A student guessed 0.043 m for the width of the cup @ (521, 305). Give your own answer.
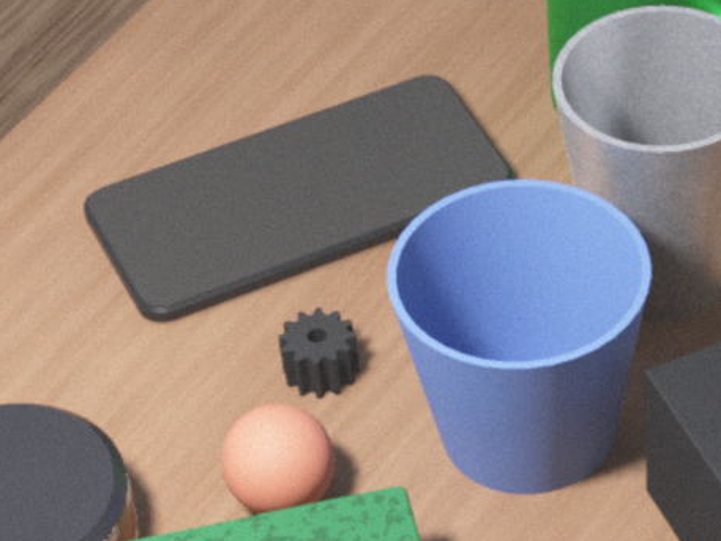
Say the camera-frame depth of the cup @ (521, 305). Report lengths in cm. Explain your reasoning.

True span ~ 8.4 cm
Edges: (393, 306), (631, 360)
Span in the image = sqrt((631 - 393)**2 + (360 - 306)**2) = 244 px
Focal length ~ 3010 px
Depth = focal length * true span / span in the image = 3010 * 8.4 / 244 = 103.6 cm
